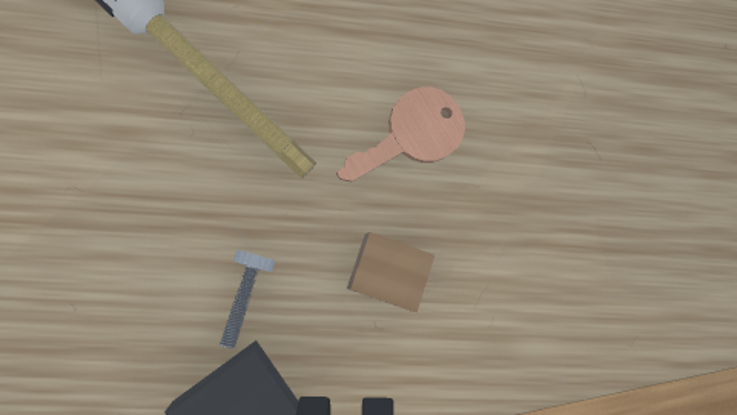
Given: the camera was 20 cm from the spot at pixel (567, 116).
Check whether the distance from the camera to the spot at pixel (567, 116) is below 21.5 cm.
Yep
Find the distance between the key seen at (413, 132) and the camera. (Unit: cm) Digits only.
18.6
